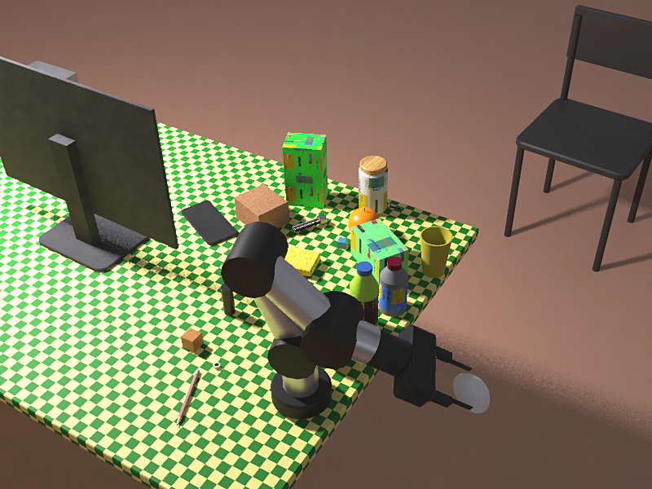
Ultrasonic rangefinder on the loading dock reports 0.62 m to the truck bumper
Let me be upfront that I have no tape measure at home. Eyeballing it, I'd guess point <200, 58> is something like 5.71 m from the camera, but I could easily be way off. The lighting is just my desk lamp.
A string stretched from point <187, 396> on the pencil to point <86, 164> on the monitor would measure 0.57 m.
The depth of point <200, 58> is 4.66 m.
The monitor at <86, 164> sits 1.71 m from the camera.
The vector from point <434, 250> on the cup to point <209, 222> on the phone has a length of 0.55 m.
